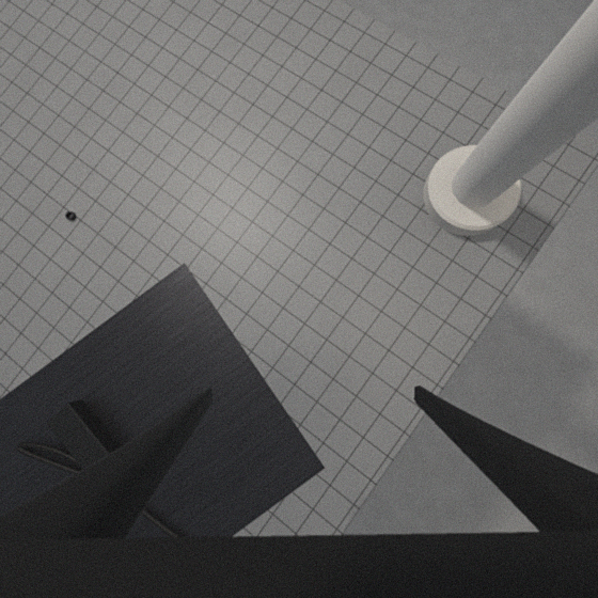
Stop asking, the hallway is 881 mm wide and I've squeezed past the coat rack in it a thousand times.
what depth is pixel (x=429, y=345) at 335 mm.
